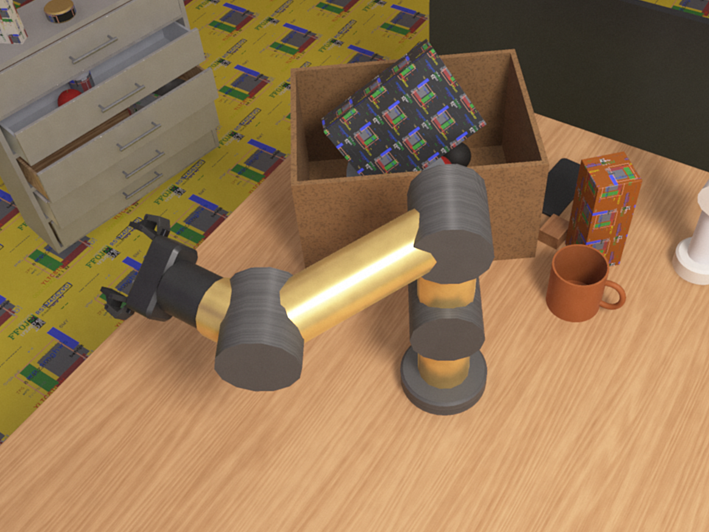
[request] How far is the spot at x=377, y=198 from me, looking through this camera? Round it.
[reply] approx. 1.3 metres
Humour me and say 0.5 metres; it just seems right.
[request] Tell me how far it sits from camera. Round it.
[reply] approx. 1.3 metres
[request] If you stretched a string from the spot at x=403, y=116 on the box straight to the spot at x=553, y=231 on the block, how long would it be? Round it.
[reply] approx. 0.3 metres
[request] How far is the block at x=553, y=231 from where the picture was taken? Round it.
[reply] approx. 1.4 metres
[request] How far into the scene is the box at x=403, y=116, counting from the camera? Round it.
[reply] approx. 1.3 metres
